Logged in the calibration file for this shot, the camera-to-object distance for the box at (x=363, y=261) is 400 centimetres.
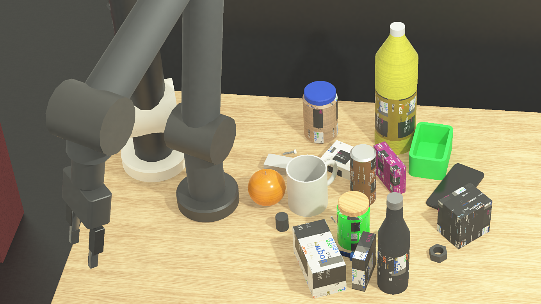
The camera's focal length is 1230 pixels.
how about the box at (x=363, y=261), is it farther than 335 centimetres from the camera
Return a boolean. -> true
